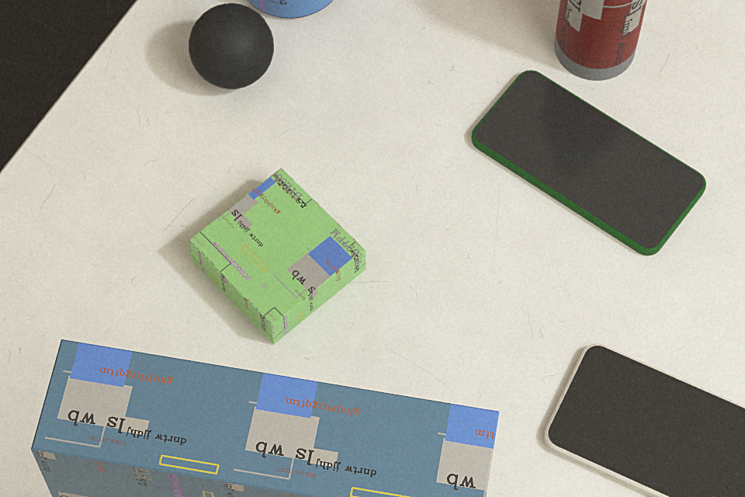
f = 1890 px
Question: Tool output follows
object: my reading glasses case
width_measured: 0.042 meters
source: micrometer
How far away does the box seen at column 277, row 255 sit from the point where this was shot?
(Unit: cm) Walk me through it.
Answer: Real size ≈ 8.2 cm
Endpoints: (230, 300), (323, 209)
Apparent size = √((323 - 230)² + (300 - 209)²) = 130 px
Depth = focal length · real size / apparent size = 1890 · 8.2 / 130 = 119.2 cm
